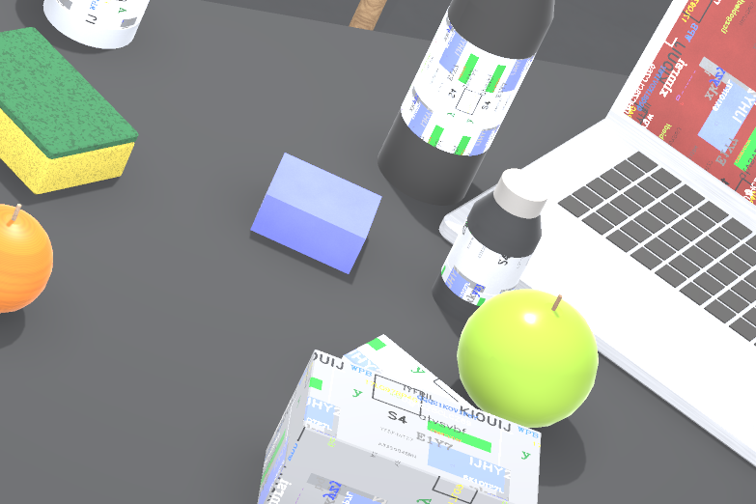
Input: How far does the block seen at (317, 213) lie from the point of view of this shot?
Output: 1.98 m.
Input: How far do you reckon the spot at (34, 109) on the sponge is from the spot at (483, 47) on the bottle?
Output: 0.28 m.
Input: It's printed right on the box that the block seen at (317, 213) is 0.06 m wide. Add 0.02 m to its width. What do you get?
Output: 0.08 m.
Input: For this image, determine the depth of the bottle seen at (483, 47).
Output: 1.91 m.
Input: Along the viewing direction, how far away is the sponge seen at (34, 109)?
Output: 1.84 m.
